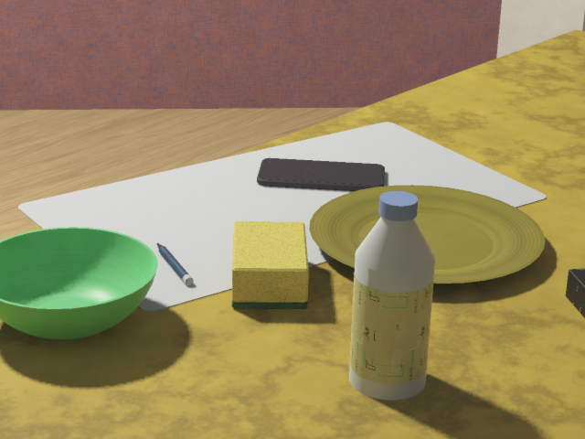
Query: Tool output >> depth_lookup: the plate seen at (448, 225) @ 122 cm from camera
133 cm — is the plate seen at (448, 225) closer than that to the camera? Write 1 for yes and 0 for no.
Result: 1
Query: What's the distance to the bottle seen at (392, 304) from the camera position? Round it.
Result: approximately 92 cm
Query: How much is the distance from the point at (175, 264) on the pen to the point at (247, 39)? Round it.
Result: approximately 252 cm
